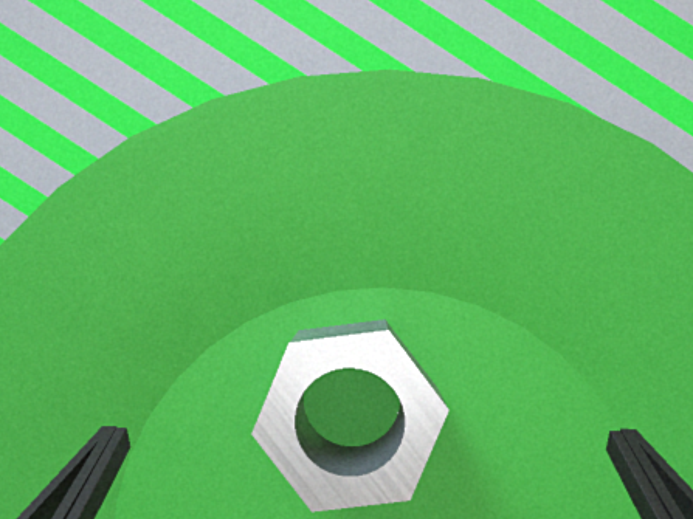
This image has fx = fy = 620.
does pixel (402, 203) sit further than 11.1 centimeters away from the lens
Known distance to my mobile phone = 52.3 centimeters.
yes
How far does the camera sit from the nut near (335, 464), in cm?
14.5 centimeters
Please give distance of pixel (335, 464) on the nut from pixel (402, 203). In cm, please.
6.4 centimeters
